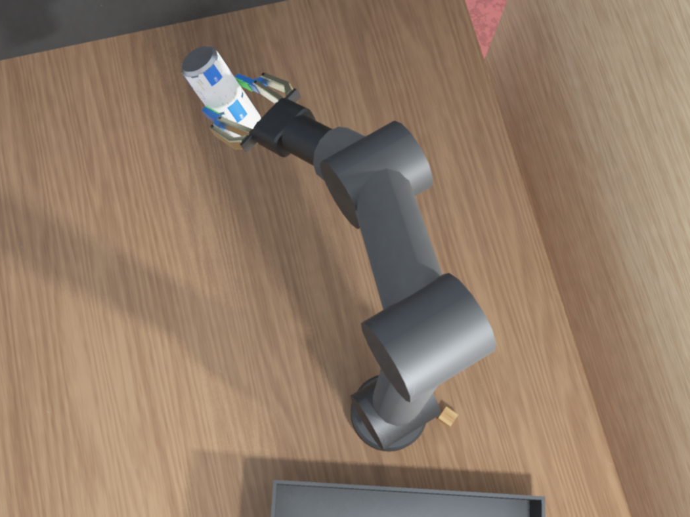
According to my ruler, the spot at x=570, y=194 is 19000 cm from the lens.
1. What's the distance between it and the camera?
I think there's been a mix-up: it looks like 168.9 cm, not 19000 cm.
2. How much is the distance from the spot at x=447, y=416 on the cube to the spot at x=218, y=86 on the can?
Approx. 58.8 cm.
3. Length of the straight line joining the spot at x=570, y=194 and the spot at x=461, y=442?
Approx. 57.6 cm.
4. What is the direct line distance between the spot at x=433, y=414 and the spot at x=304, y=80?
Approx. 61.3 cm.
